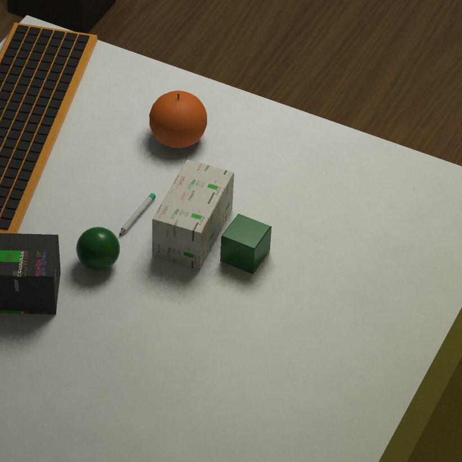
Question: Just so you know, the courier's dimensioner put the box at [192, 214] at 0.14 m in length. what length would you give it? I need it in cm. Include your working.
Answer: Physical size = 14.0 cm (as stated)
There's nothing to calculate: the length is 14.0 cm.
